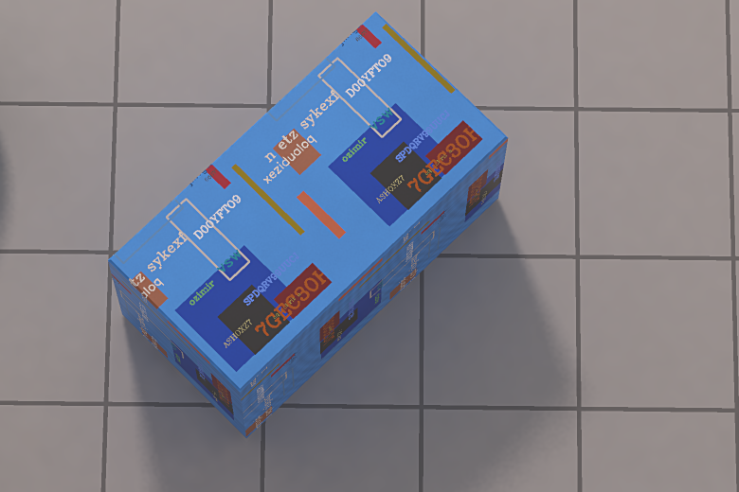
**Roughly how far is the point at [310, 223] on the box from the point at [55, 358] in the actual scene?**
12.4 centimeters

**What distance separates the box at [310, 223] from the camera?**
110.9 centimeters

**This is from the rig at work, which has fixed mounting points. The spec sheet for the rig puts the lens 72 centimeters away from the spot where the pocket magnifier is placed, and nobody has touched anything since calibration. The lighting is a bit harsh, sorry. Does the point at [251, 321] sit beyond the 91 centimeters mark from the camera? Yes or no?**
Yes

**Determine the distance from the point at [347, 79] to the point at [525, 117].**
10.1 centimeters

